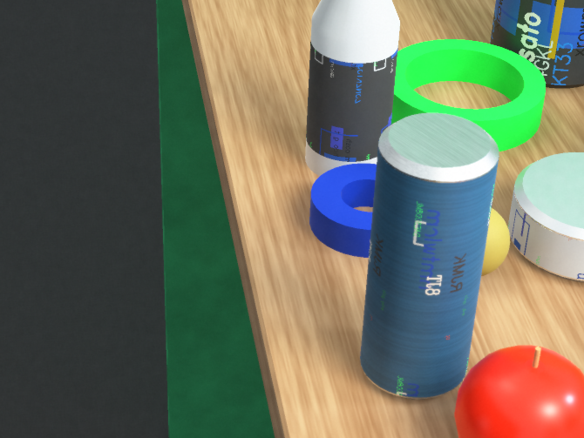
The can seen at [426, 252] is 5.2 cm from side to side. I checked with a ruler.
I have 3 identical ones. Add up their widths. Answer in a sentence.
That would be 15.6 cm.
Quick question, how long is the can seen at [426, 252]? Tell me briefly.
13.9 cm end to end.
